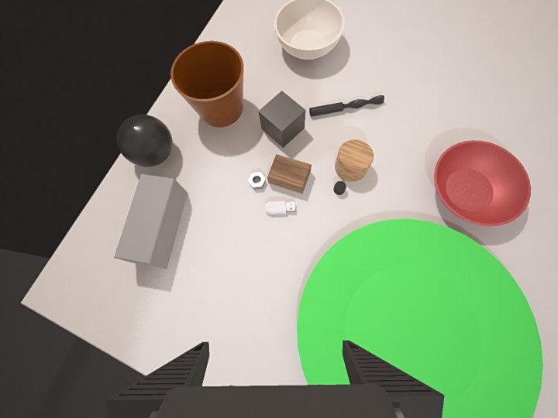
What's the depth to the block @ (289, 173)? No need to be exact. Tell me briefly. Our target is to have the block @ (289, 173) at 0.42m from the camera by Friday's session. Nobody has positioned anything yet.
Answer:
Approximately 0.39m.
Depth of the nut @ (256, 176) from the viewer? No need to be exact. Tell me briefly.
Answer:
Roughly 0.41m from the viewpoint.
